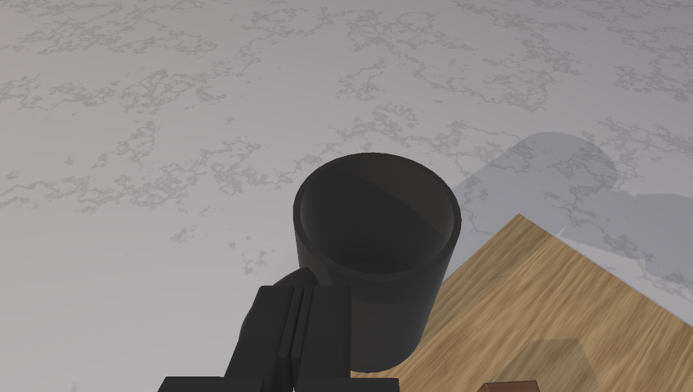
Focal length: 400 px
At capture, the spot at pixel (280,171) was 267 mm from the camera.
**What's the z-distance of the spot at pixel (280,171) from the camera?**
267 mm from the camera.

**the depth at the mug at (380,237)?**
The camera is 196 mm from the mug at (380,237).

